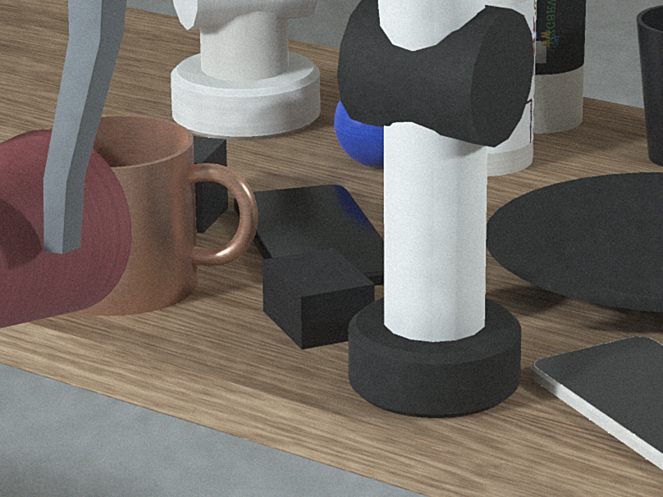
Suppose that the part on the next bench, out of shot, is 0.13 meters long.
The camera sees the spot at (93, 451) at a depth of 2.819 meters.
